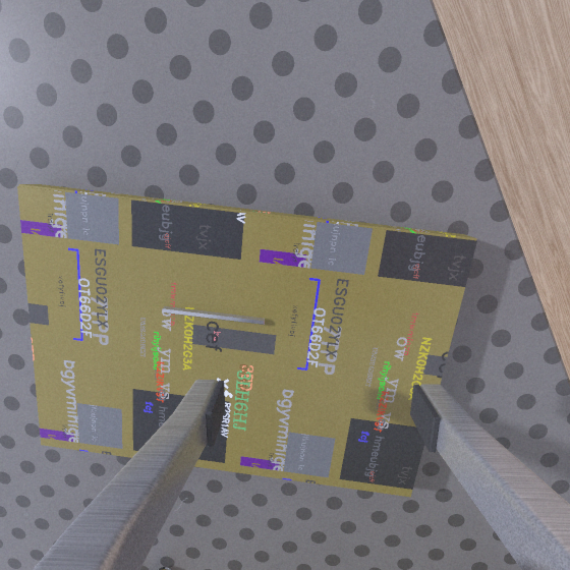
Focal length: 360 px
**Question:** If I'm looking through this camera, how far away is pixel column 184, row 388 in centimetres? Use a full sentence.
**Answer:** Relative to the camera, pixel column 184, row 388 sits at a depth of 19.6 cm.

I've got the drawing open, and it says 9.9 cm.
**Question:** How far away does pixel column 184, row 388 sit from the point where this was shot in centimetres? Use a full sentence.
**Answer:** The z-distance from the camera to pixel column 184, row 388 is 9.9 cm.

